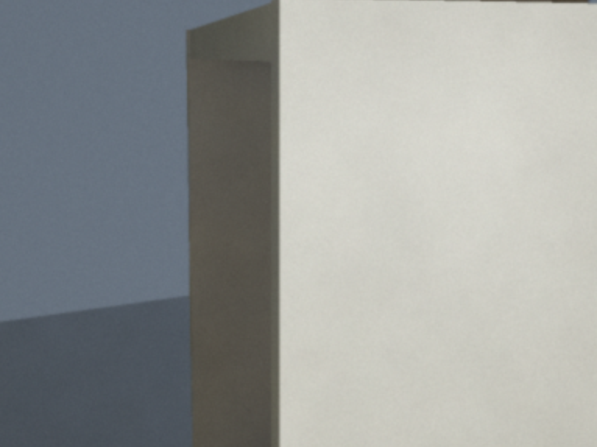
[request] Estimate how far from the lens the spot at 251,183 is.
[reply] 59.7 cm
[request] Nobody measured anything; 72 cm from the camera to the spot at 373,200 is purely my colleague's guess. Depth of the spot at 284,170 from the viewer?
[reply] 27.2 cm
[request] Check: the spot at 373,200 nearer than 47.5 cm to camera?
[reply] Yep
